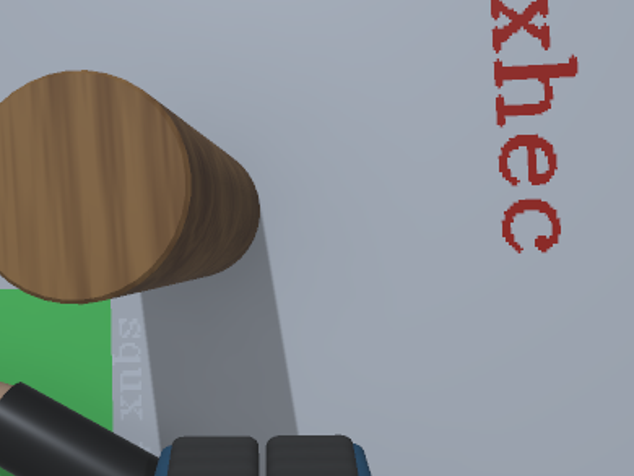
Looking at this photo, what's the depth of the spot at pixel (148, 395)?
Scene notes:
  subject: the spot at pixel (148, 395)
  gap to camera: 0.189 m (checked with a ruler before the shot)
0.189 m
